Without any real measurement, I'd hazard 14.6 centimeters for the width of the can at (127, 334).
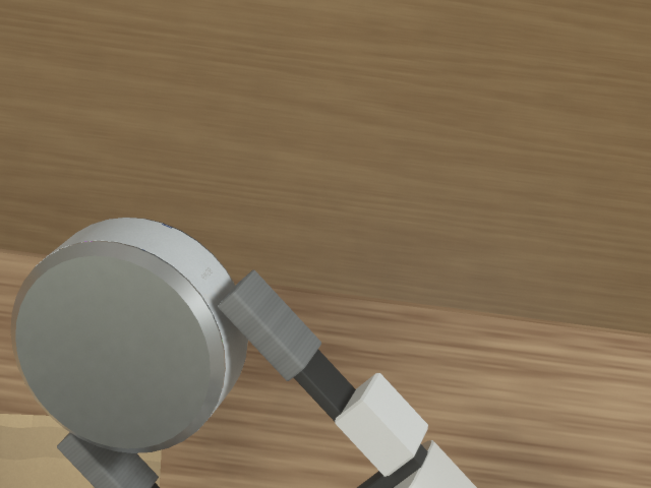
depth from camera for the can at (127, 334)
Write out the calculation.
True span ≈ 8.7 cm
Edges: (49, 415), (211, 253)
Apparent span = √((211 - 49)² + (415 - 253)²) = 229 px
Focal length ≈ 1620 px
Depth = focal length · true span / apparent span = 1620 · 8.7 / 229 = 61.5 cm
